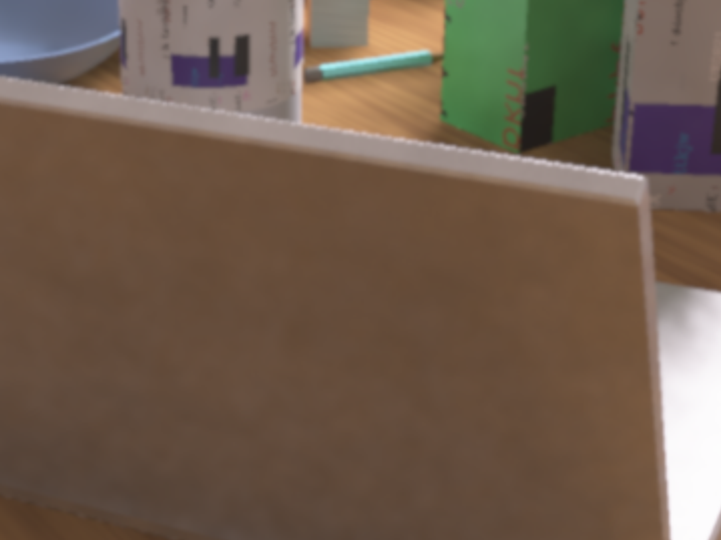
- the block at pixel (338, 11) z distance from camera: 1093 millimetres
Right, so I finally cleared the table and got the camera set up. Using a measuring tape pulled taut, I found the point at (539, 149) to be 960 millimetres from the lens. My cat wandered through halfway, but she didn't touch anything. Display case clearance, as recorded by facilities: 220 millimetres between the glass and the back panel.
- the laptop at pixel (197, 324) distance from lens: 516 millimetres
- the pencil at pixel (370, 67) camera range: 1051 millimetres
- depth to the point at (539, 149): 960 millimetres
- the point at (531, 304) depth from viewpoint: 453 millimetres
